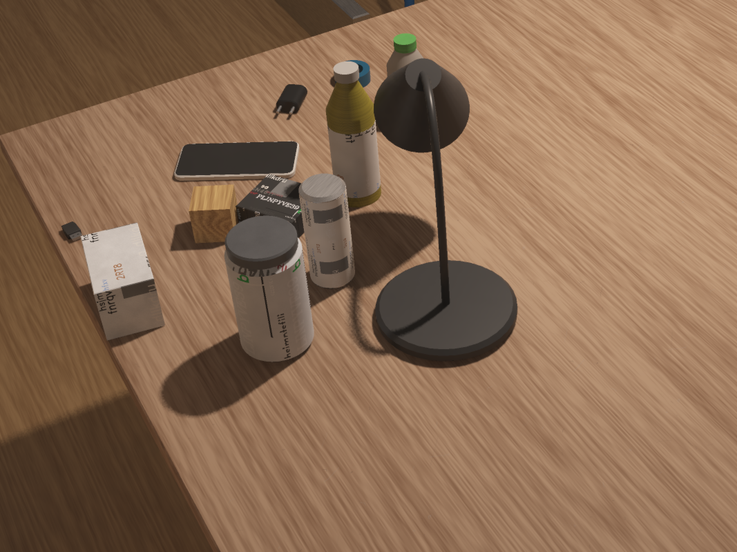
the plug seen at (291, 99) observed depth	1.756 meters
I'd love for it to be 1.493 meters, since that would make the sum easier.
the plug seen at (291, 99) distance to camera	1.756 meters
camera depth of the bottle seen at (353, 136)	1.518 meters
